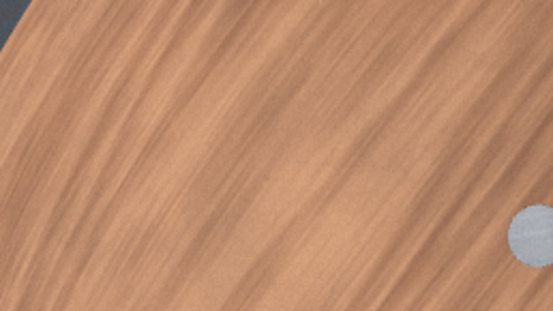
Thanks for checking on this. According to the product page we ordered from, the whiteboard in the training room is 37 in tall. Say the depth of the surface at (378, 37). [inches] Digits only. 7.4
